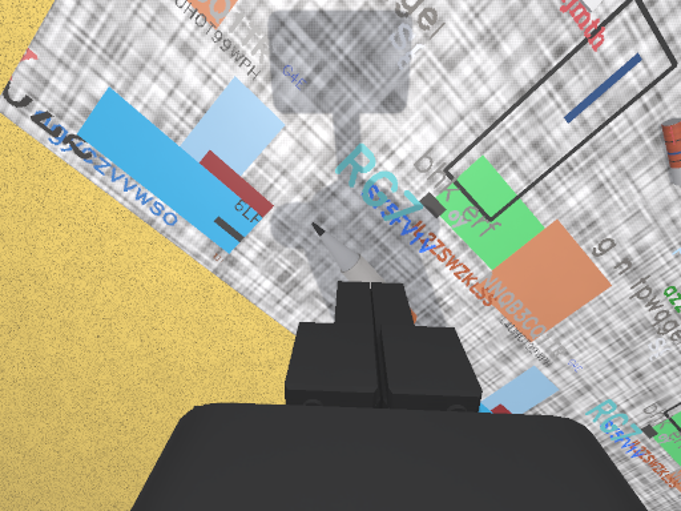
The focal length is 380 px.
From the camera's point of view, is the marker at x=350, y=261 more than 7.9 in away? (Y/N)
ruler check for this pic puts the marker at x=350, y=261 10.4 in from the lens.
Y
